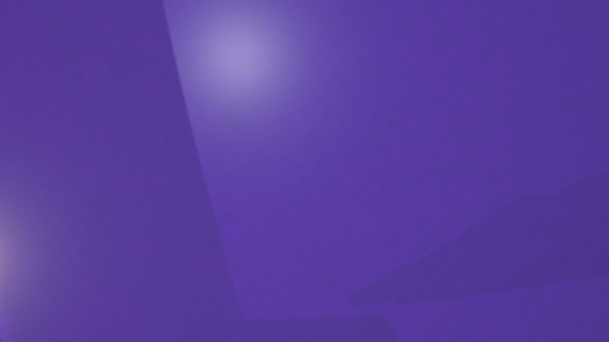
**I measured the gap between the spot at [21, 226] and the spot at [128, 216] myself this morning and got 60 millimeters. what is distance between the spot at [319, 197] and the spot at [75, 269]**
124 millimeters

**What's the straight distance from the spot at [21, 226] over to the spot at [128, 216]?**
60 millimeters

